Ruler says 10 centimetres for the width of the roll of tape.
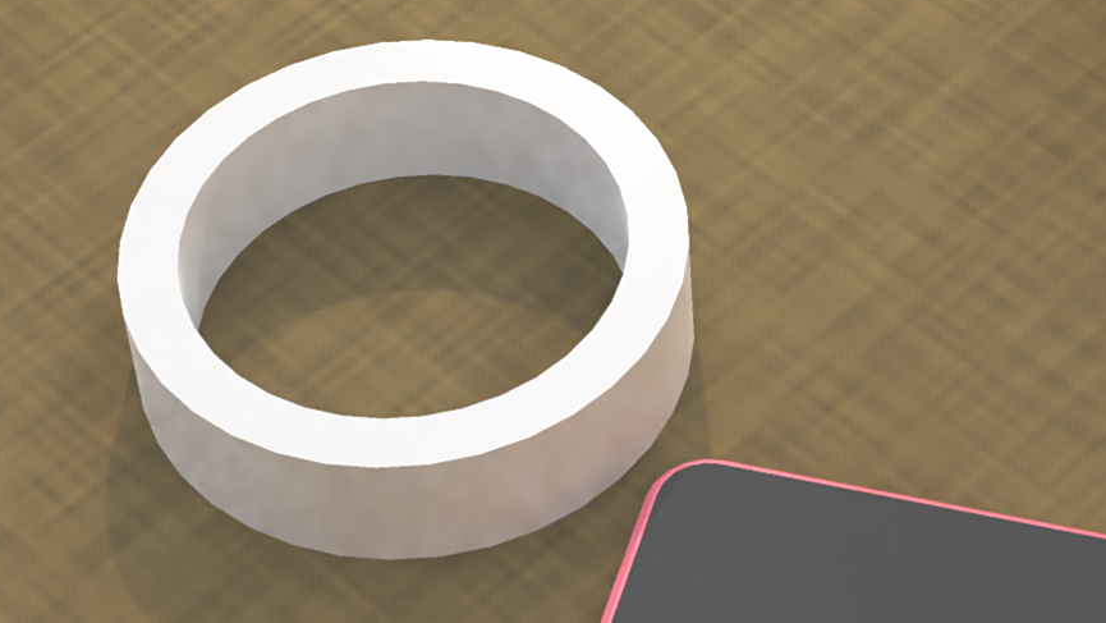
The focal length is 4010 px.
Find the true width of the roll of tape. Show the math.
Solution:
Real size ≈ 10.0 cm (as stated)
So the width is 10.0 cm.
